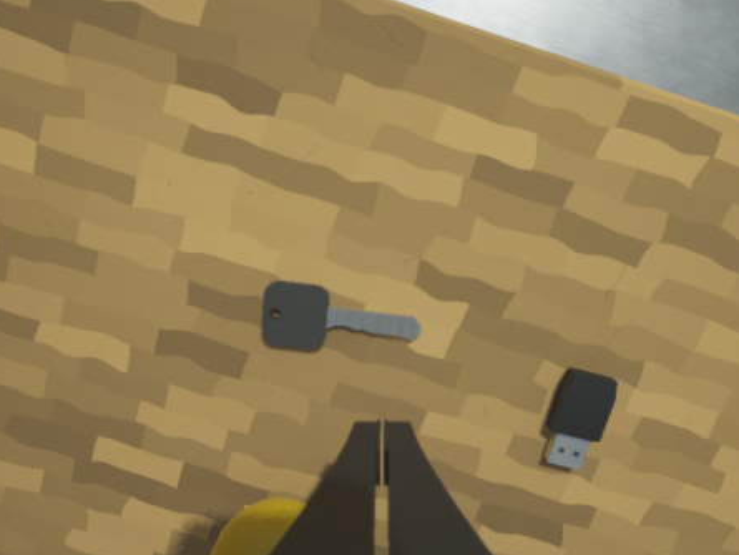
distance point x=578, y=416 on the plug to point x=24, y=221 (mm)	197
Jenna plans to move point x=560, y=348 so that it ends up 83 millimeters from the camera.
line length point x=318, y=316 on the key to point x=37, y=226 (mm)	98
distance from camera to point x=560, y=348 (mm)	179
